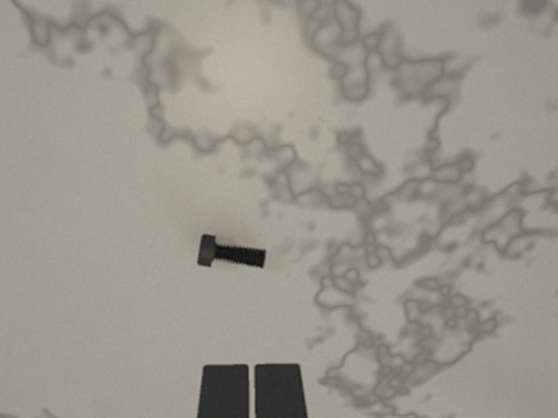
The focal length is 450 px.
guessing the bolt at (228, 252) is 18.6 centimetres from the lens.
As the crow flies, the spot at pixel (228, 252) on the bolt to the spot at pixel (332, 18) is 8.9 centimetres.
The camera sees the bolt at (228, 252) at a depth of 16.8 centimetres.
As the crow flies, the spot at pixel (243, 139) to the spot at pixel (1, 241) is 10.3 centimetres.
